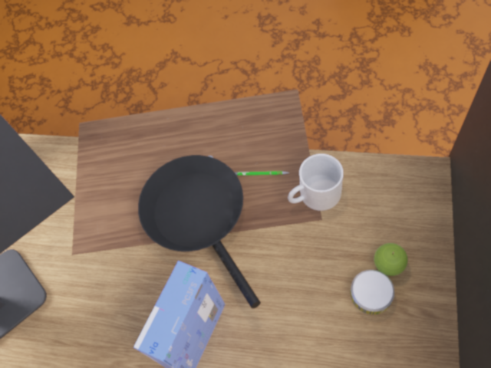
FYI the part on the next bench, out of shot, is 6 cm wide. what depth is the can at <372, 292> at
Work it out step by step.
Physical size ≈ 8.4 cm
Opposite edges: (350, 292), (393, 292)
Size in the image = 393 - 350 = 43 px
Focal length ≈ 530 px
Distance = focal length · physical size / size in the image = 530 · 8.4 / 43 = 103.5 cm
